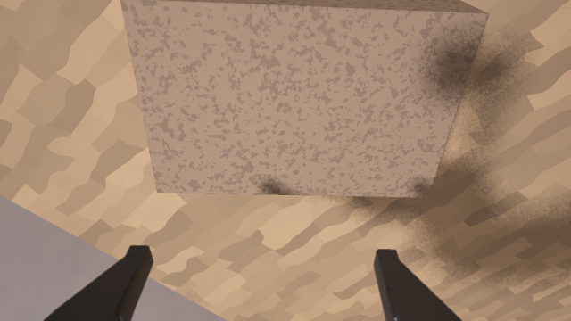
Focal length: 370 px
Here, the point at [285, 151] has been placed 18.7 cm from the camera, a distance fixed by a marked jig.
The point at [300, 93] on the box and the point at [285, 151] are 3.2 cm apart.
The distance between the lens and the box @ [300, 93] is 17 cm.
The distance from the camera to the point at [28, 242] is 47.9 cm.
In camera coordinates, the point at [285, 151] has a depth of 18.7 cm.
